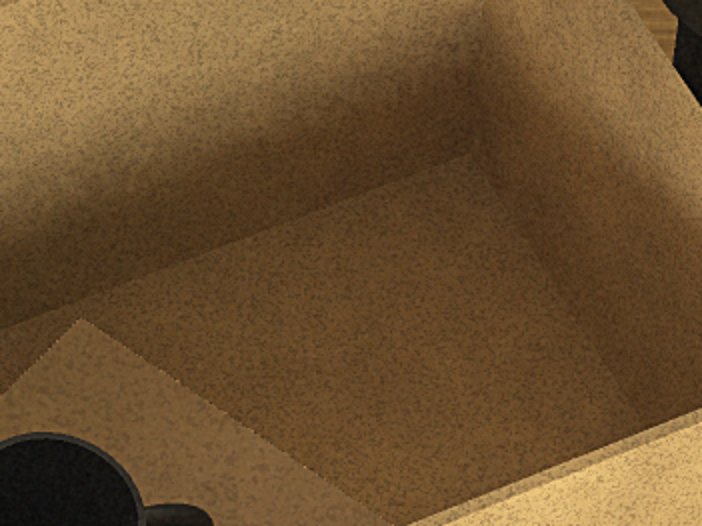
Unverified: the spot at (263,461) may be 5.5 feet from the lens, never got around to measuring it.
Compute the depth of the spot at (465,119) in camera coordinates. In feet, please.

7.3 feet.

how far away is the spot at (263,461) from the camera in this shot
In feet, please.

6.9 feet.

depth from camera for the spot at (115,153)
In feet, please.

6.9 feet.

